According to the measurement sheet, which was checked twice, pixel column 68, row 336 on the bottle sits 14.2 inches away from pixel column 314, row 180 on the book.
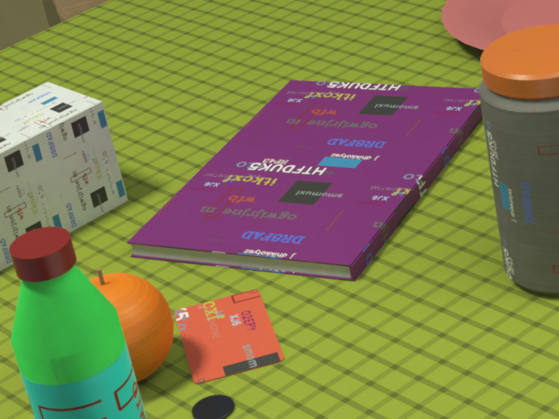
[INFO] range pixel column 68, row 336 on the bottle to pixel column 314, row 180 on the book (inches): 14.2
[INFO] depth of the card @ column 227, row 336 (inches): 39.4
